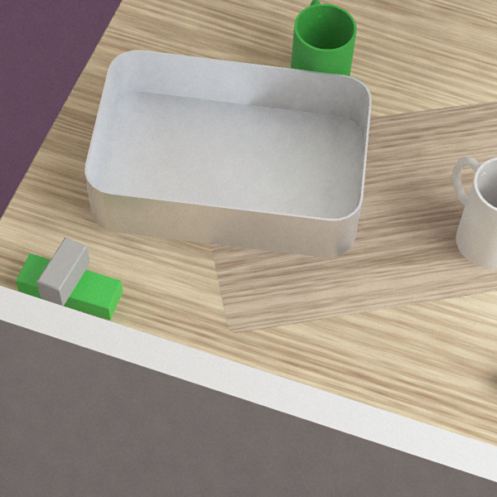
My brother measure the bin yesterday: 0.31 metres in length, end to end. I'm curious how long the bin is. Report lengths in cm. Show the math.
Actual size = 31.0 cm (given)
There's nothing to calculate: the length is 31.0 cm.
